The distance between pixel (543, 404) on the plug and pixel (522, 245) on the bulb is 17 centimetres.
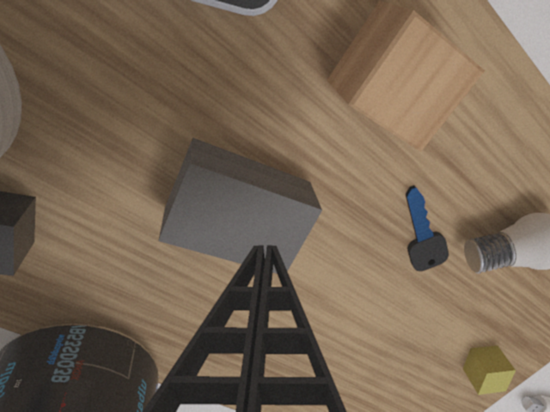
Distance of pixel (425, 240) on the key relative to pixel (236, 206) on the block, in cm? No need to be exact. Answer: 10 centimetres
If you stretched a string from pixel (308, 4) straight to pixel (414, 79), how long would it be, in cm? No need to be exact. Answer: 5 centimetres
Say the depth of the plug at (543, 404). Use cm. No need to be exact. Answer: 28 centimetres
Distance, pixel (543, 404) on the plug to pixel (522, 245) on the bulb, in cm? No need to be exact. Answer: 17 centimetres
